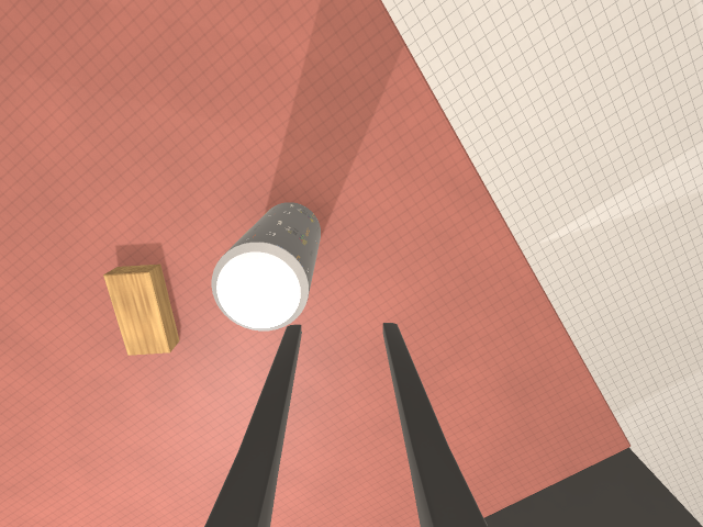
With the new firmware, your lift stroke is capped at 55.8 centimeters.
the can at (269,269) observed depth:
18.9 centimeters
